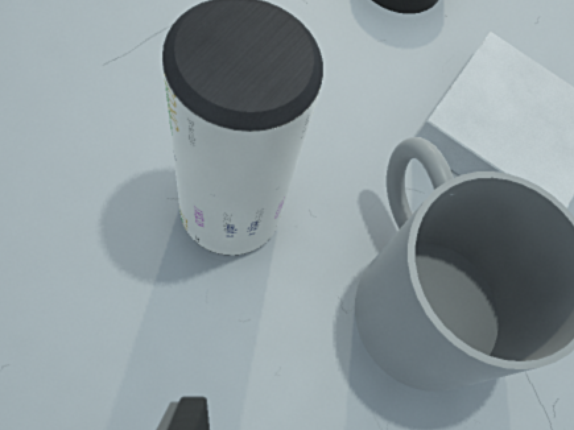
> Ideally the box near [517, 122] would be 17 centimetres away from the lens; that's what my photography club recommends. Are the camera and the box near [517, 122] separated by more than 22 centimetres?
Yep.
